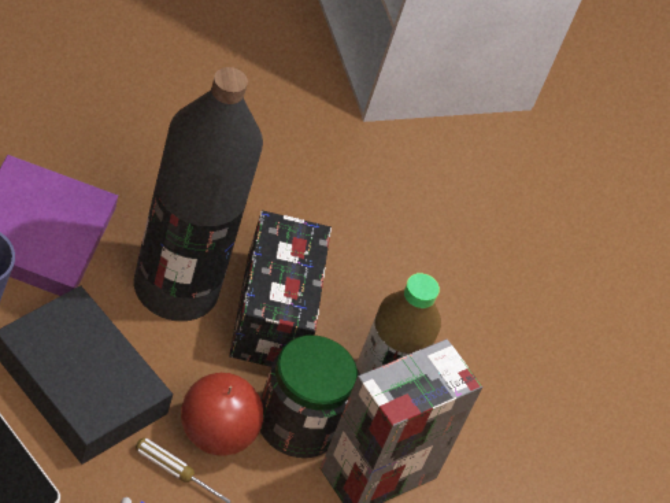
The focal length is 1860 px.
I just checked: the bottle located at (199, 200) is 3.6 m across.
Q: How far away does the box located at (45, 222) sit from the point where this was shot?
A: 1.88 m
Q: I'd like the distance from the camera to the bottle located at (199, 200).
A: 1.71 m
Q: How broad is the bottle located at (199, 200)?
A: Roughly 0.09 m. The 3.6 m figure must have the wrong number or unit.
